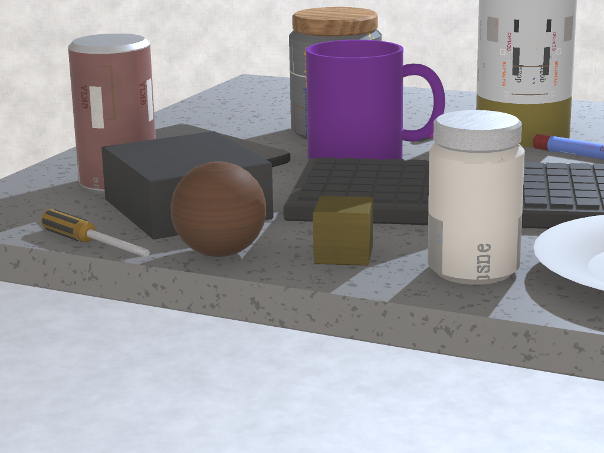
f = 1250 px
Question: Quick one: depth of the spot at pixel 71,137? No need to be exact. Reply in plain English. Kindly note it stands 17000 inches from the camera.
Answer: About 141 inches, going by the photo. Is 17000 inches a typo?

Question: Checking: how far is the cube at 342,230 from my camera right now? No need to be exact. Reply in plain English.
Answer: It's 34 inches away.

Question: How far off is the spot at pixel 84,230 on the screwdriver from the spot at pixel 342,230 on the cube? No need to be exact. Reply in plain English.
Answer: Somewhere around 8 inches.

